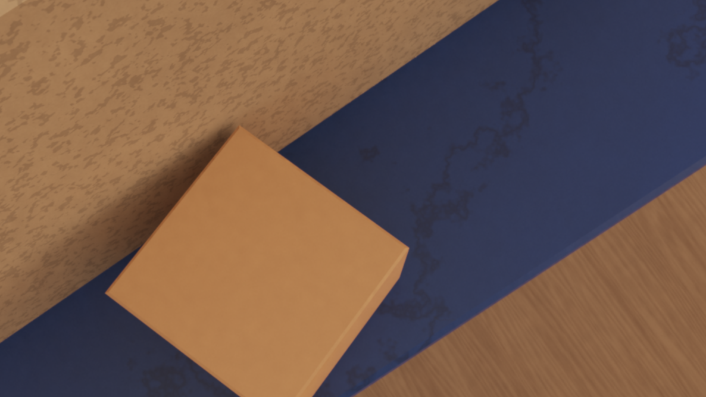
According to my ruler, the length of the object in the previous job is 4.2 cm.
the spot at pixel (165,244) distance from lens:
27 cm
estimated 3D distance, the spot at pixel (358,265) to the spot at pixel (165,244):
5.2 cm
